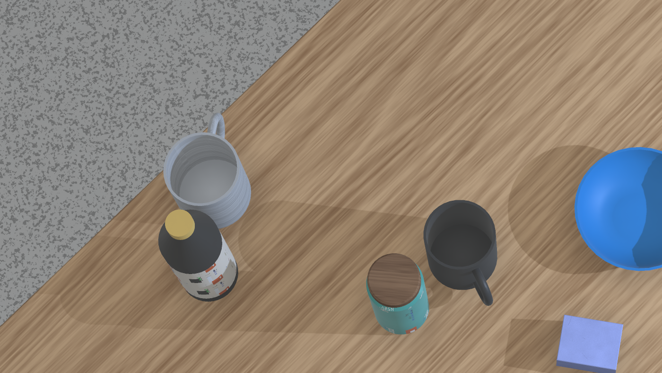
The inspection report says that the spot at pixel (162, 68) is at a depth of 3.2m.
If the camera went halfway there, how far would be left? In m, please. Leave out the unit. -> 1.6
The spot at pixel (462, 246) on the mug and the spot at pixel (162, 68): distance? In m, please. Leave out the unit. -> 0.98
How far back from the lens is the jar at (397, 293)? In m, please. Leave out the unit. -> 2.2
